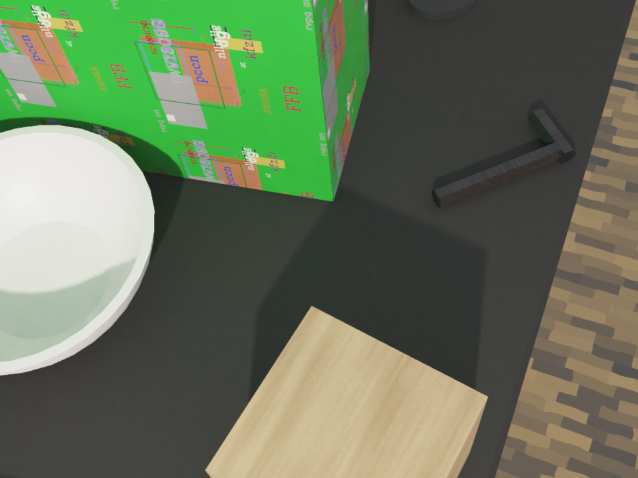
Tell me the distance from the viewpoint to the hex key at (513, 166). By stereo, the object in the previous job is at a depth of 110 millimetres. 257 millimetres.
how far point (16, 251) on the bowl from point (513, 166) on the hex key 166 millimetres.
